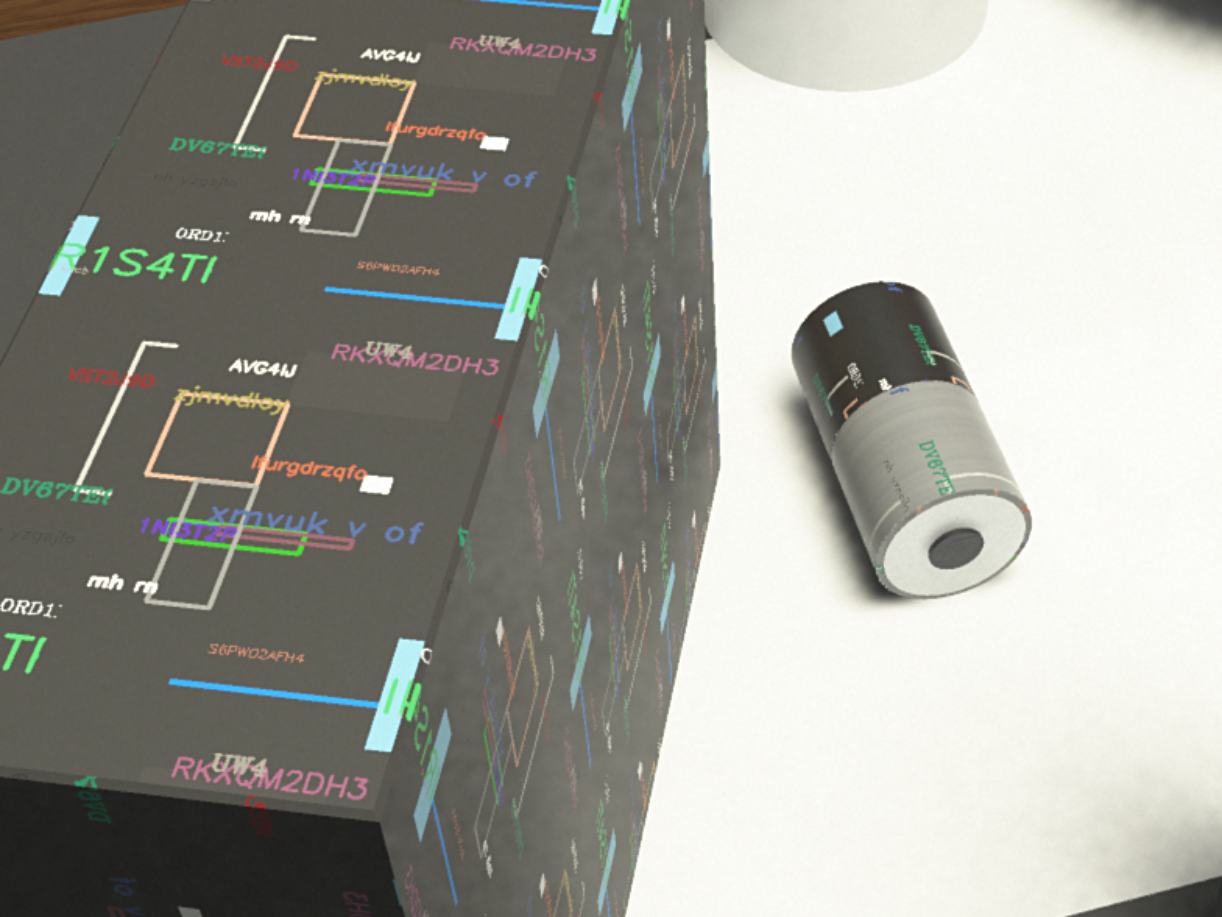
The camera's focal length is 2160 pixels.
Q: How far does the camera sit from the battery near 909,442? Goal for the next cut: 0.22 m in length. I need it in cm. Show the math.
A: Physical size ≈ 6.8 cm
Endpoints: (836, 293), (974, 586)
Apparent size = √((974 − 836)² + (586 − 293)²) = 324 px
Distance = focal length × physical size / apparent size = 2160 × 6.8 / 324 = 45.3 cm
